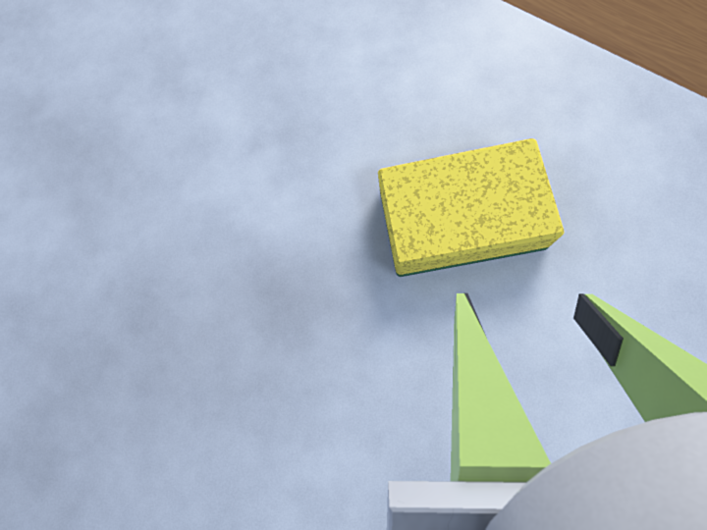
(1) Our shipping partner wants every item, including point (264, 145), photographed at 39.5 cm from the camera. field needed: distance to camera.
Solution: Approximately 30.6 cm
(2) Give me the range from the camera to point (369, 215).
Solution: Approximately 28.6 cm
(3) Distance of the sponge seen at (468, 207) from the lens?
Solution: Approximately 24.9 cm
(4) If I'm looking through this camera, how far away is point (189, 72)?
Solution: Approximately 32.8 cm
